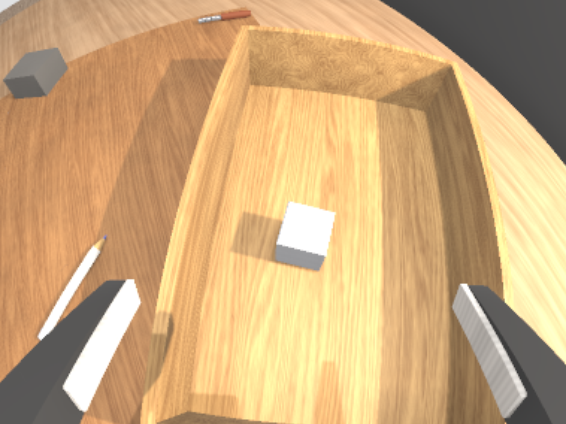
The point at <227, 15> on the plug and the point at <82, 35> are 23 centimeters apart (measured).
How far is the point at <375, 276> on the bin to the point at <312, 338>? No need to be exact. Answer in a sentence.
I get 7 centimeters.
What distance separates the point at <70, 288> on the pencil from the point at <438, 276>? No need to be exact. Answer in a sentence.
It comes to 29 centimeters.
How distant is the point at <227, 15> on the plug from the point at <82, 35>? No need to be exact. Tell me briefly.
23 centimeters
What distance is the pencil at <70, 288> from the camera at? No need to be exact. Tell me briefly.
21 centimeters from the camera.
